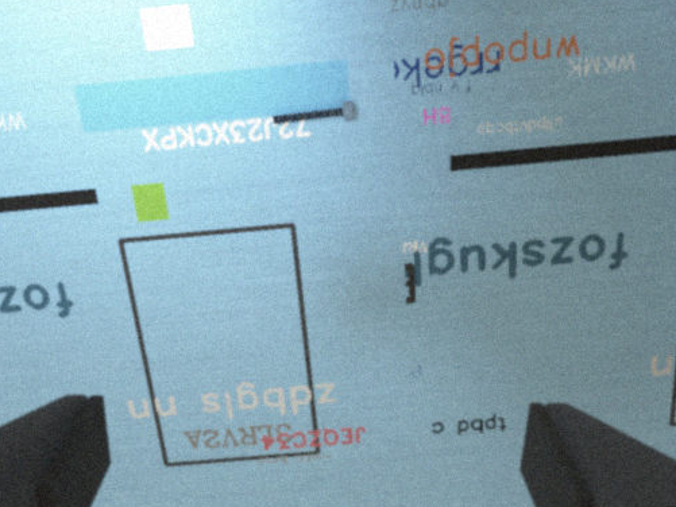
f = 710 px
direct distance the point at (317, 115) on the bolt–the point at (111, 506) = 21.7 centimetres
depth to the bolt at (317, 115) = 28.3 centimetres
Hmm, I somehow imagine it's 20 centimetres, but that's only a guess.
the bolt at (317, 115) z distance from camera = 28.3 centimetres
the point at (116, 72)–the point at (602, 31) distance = 18.8 centimetres
